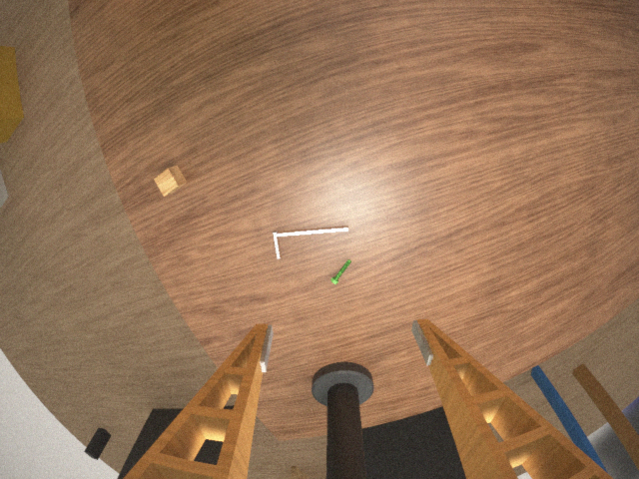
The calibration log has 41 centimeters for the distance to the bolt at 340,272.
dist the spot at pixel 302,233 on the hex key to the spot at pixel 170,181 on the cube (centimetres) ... 19.7
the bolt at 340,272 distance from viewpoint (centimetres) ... 41
